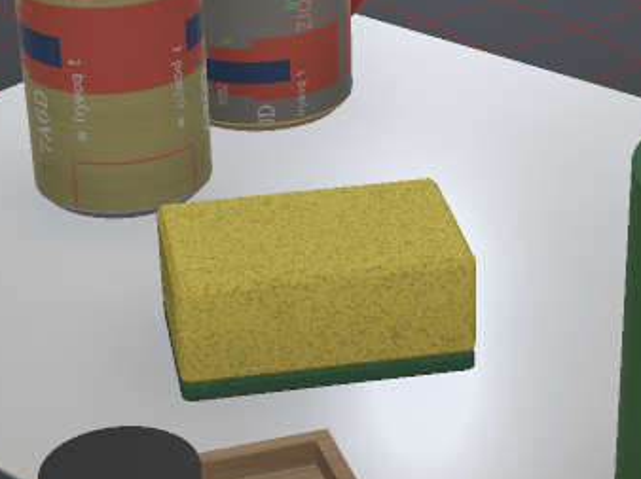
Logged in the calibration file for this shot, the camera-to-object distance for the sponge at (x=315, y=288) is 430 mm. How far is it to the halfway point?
215 mm
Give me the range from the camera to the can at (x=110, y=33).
493 mm
